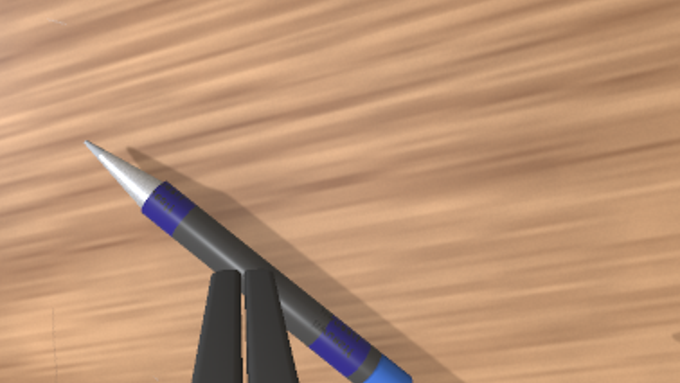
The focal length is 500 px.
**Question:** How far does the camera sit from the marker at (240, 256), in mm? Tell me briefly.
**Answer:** The marker at (240, 256) is at a depth of 164 millimeters.

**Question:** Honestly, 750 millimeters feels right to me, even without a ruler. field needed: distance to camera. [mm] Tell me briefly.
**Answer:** The camera sees the marker at (240, 256) at a depth of 164 millimeters.

